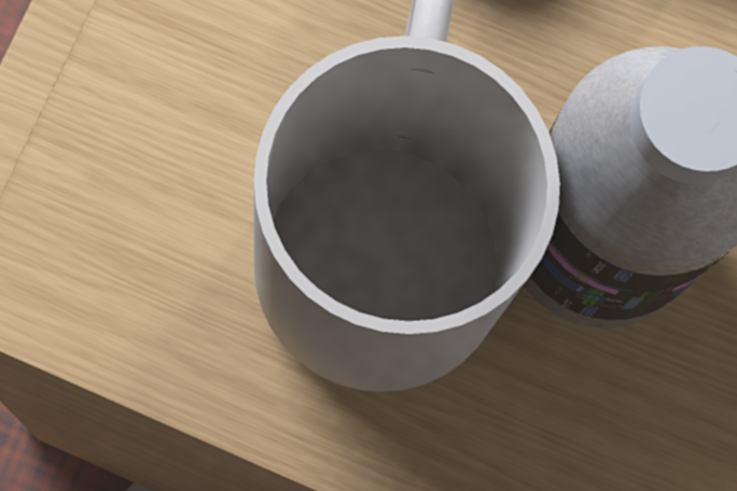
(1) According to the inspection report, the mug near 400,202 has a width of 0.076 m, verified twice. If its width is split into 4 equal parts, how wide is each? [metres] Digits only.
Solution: 0.019
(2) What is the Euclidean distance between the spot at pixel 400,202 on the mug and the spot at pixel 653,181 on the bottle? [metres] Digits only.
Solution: 0.131
